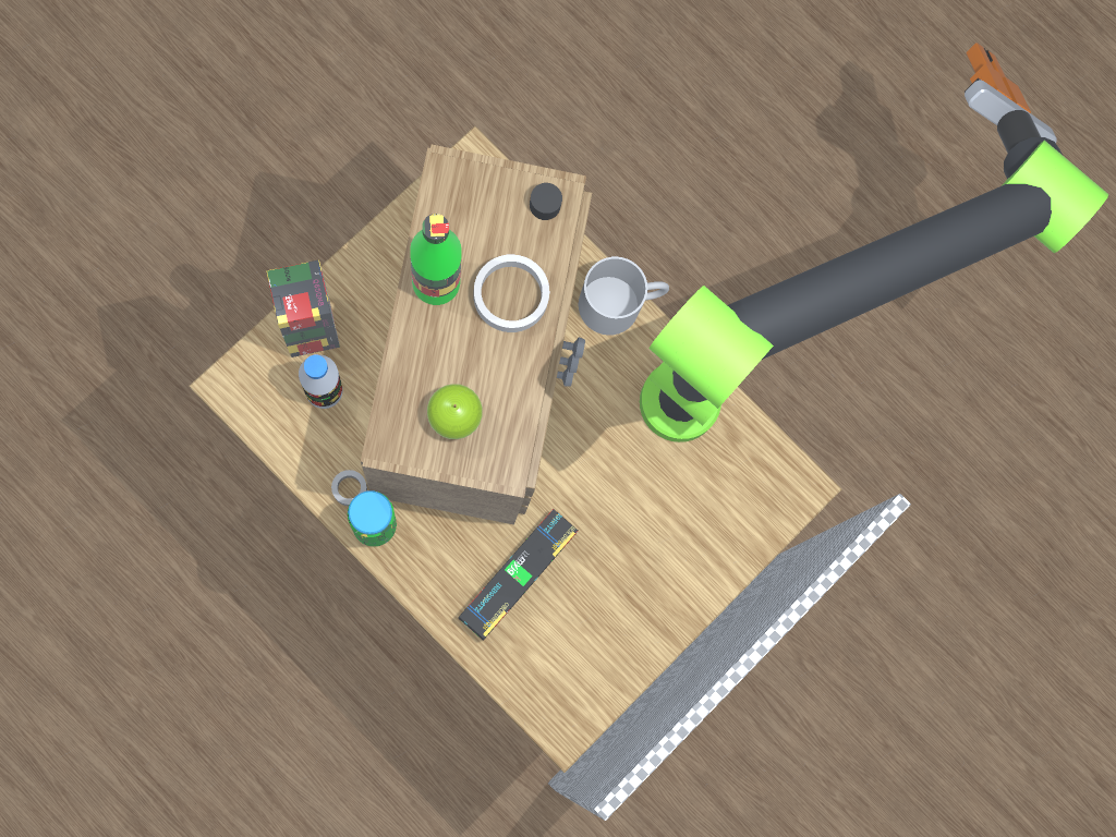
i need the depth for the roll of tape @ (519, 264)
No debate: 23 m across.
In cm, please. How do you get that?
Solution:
23 m can't be right, so I'll go by the picture.
Actual span ≈ 9.3 cm
Endpoints: (473, 293), (548, 293)
Apparent span = 548 - 473 = 75 px
Focal length ≈ 1630 px
Depth = focal length * actual span / apparent span = 1630 * 9.3 / 75 = 202.1 cm
